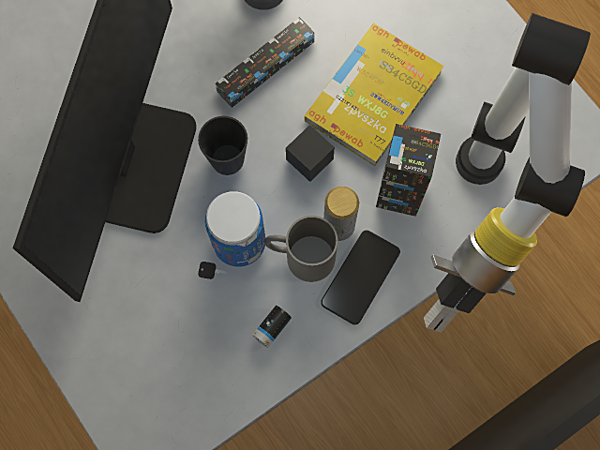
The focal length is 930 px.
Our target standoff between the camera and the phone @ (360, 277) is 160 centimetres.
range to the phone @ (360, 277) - 151.3 centimetres
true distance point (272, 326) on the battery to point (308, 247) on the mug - 15.1 centimetres
